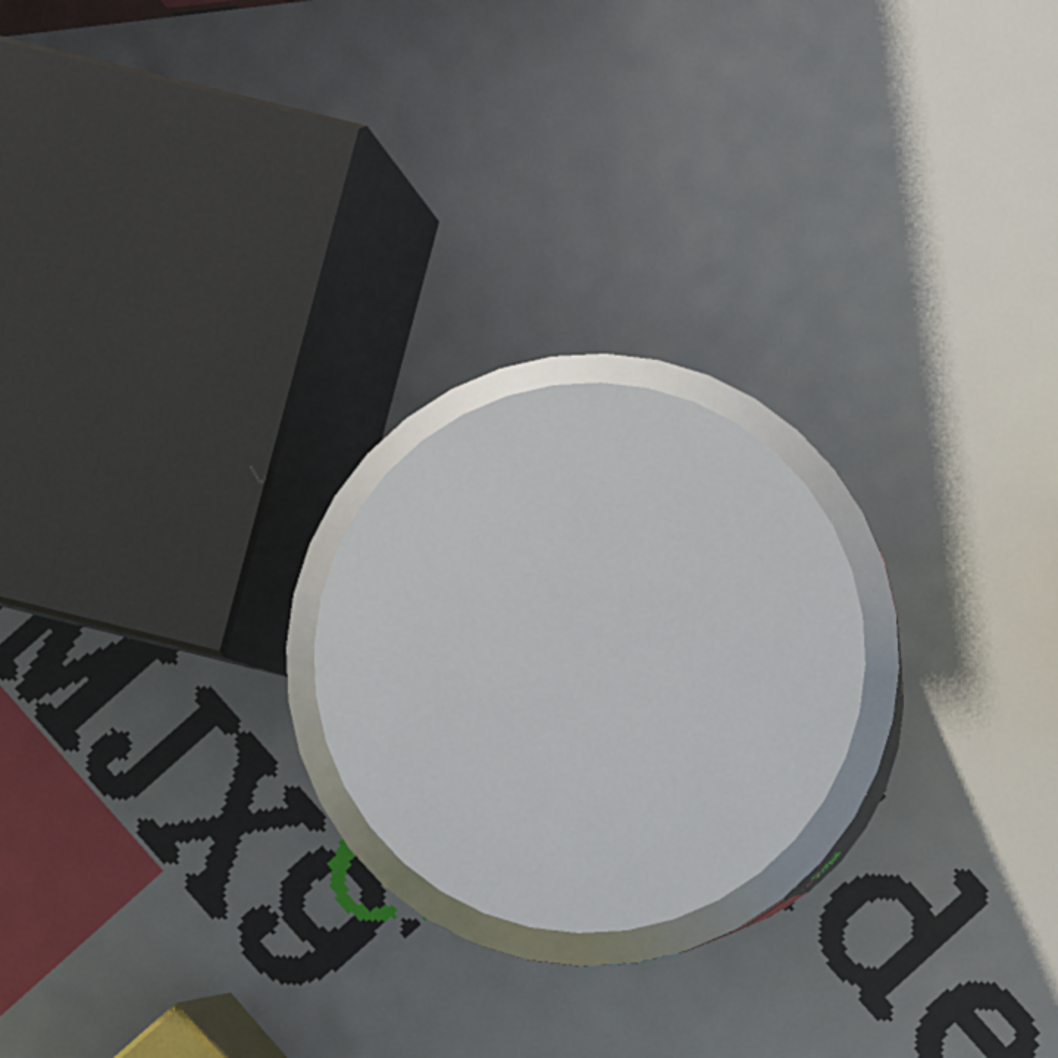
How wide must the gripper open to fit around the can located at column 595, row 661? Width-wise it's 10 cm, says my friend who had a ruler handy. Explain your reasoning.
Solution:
True size ≈ 10.0 cm, as given
So the width is 10.0 cm.
